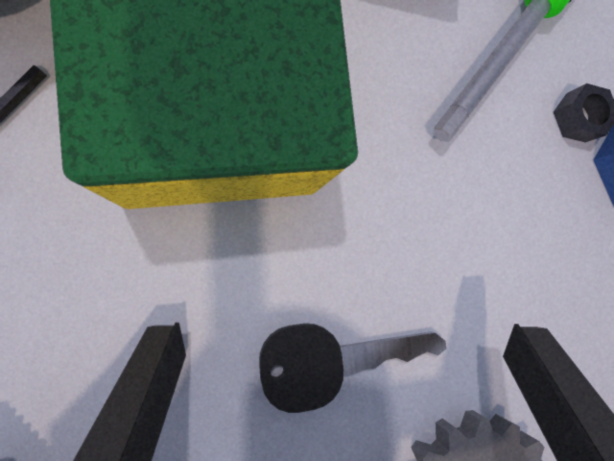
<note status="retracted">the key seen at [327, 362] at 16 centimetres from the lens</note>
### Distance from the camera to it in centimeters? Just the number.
11.6

